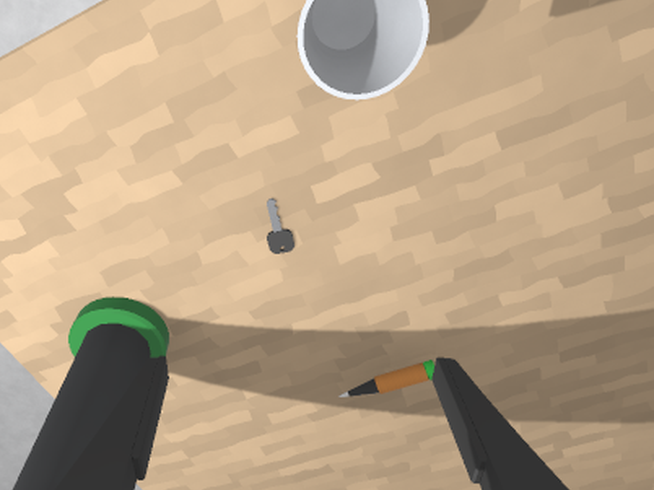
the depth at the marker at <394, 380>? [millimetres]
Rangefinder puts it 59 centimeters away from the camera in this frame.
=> 590 millimeters
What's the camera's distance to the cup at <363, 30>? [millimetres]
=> Approx. 394 millimeters
